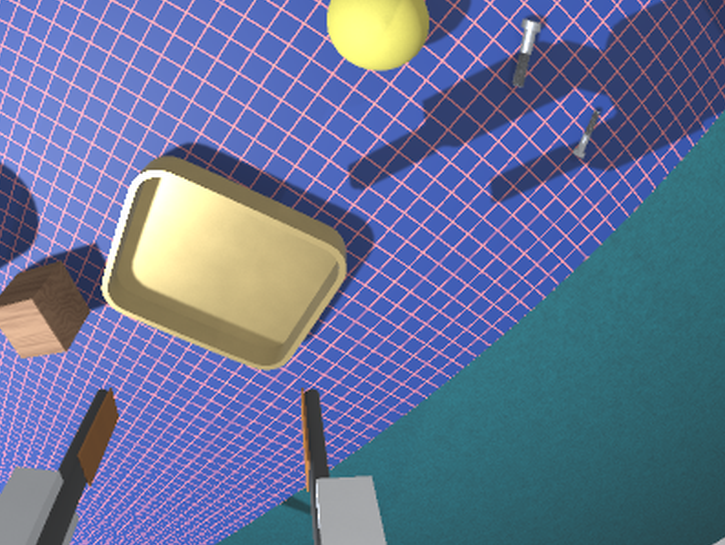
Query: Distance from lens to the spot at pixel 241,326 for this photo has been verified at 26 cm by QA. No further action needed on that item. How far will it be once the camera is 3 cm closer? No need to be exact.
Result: 23 cm
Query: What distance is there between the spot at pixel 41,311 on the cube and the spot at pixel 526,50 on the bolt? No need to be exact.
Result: 26 cm
